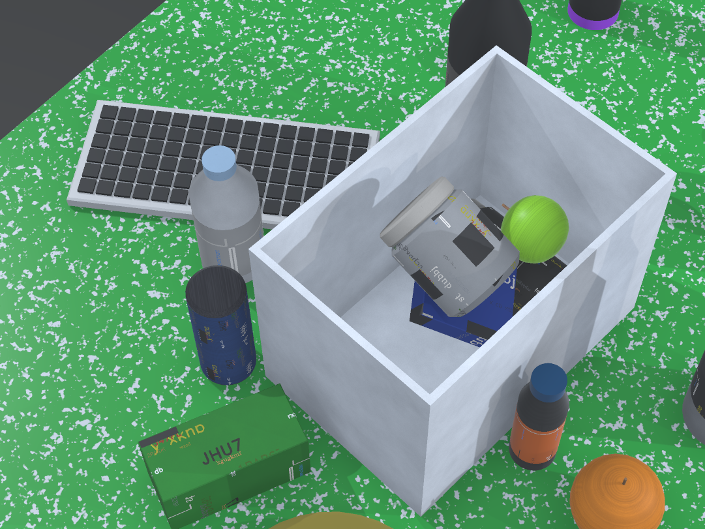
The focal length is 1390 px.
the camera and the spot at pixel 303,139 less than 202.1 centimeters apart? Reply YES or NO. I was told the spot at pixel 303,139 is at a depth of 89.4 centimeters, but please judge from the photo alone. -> YES.
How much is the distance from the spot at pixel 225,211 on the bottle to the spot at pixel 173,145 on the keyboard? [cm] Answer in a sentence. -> That's roughly 19.9 centimeters.
